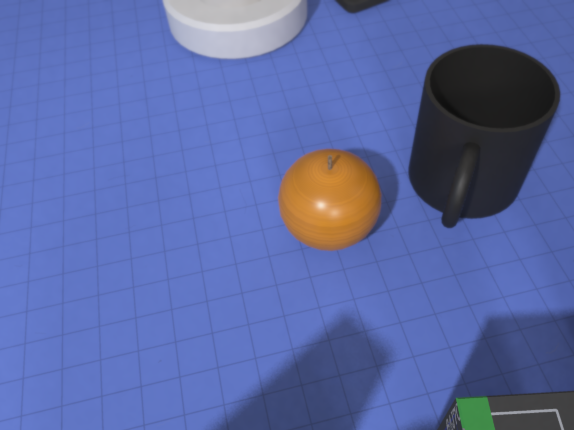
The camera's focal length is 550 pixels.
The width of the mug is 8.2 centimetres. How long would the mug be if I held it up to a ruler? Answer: 12.1 centimetres.
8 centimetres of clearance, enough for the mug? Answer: Nope.
